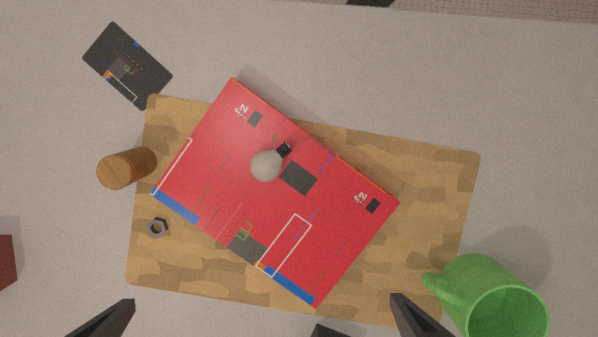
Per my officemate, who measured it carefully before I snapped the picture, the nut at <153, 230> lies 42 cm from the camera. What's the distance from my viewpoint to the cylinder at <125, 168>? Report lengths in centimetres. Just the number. 34.7
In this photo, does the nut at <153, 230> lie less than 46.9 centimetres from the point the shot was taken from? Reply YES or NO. YES
